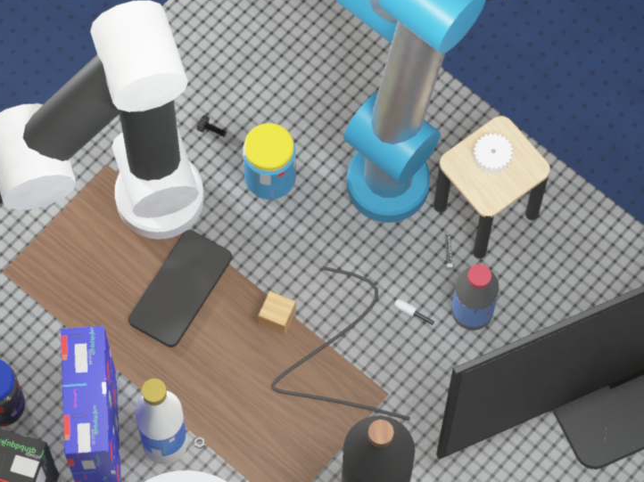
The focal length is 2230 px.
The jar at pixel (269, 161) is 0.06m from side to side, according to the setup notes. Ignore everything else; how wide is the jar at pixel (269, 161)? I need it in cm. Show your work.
True size = 6.0 cm (as stated)
No estimate is needed, so the answer is 6.0 cm.
